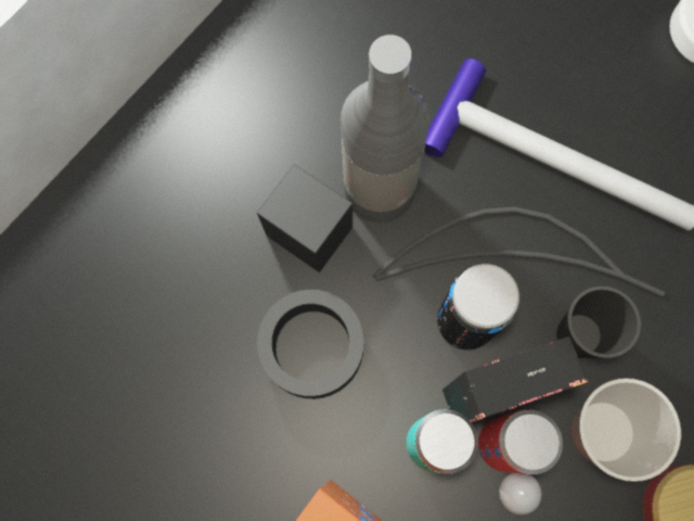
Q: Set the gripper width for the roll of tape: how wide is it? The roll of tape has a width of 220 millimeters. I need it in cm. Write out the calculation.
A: Actual span ~ 22.0 cm (from the question)
So the width is 22.0 cm.
